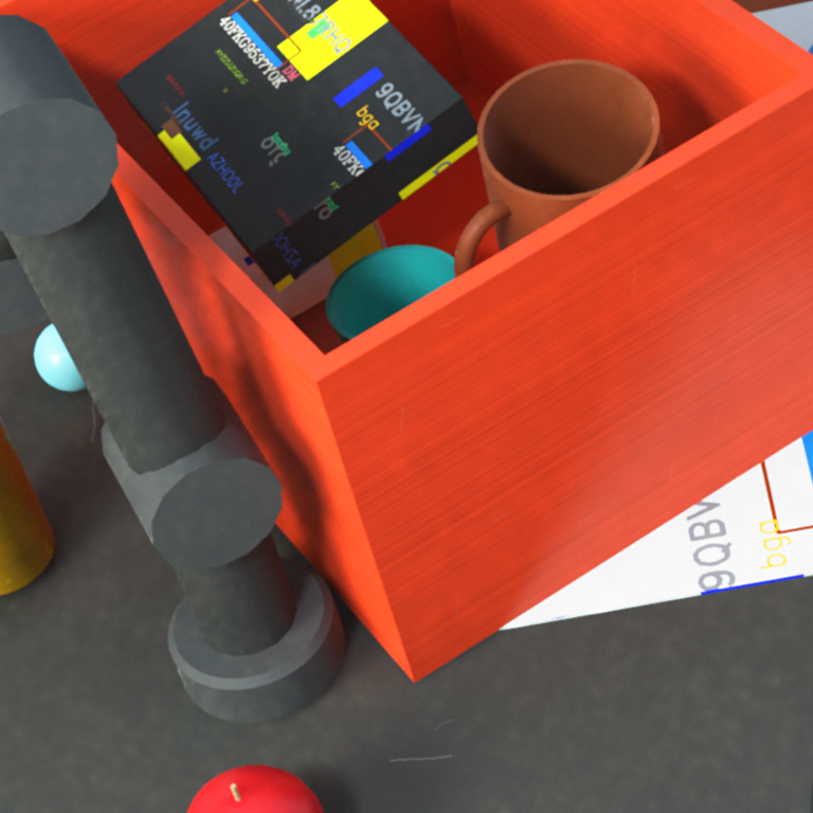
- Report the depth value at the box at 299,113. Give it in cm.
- 137 cm.
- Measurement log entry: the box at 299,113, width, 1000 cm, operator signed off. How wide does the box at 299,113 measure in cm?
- About 14 cm, going by the photo. Is 1000 cm a typo?
